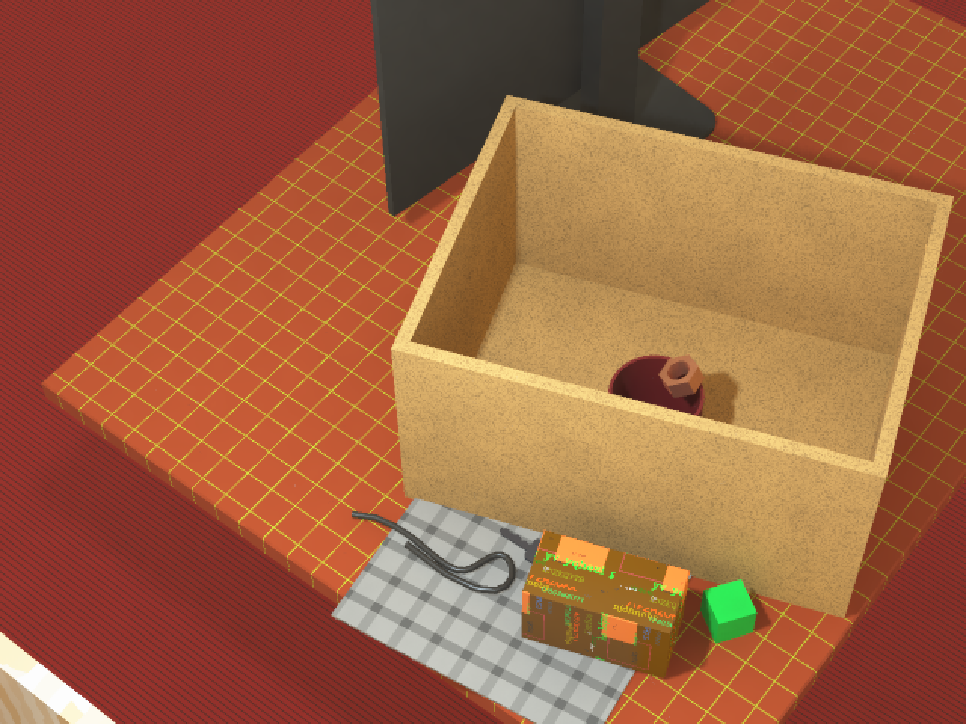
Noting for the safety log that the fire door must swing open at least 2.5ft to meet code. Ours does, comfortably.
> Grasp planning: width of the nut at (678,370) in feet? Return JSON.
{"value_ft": 0.1}
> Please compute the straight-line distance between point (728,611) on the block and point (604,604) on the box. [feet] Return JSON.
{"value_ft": 0.4}
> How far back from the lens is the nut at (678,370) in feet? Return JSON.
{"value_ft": 5.3}
